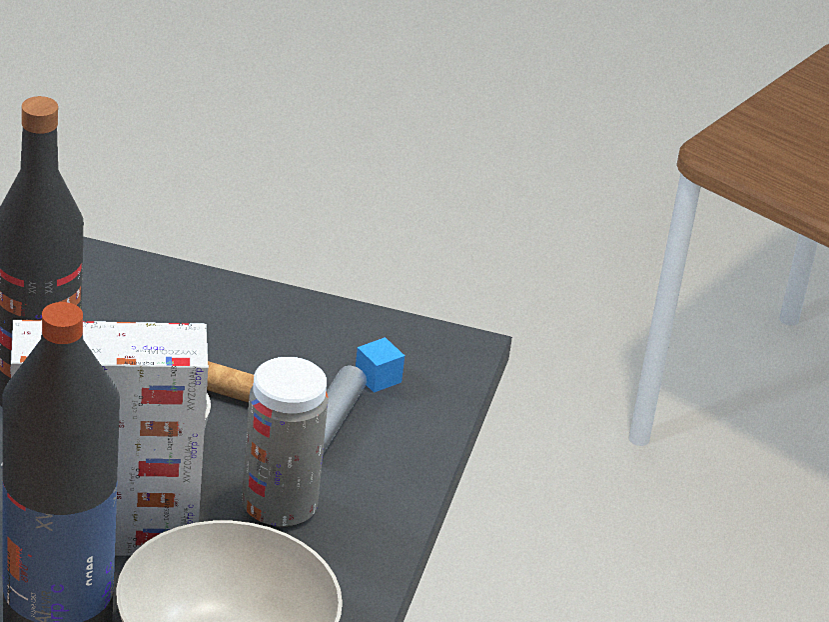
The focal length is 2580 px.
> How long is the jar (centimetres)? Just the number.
15
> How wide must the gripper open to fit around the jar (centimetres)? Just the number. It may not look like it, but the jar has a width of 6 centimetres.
6
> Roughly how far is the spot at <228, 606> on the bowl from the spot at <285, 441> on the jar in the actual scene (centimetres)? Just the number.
14
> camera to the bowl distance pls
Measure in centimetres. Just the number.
201
